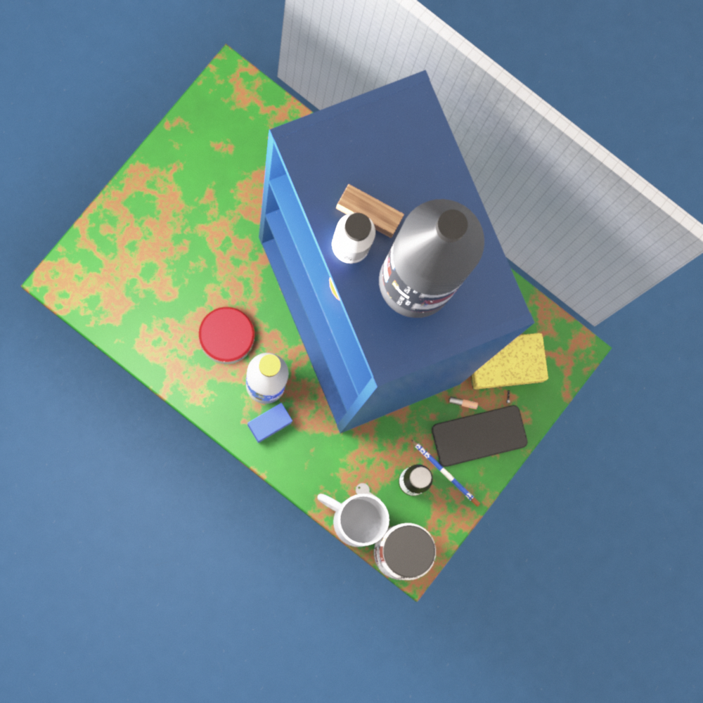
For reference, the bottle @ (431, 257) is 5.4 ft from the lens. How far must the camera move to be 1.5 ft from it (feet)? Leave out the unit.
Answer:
3.9
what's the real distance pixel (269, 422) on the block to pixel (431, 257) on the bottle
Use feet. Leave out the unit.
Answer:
2.8
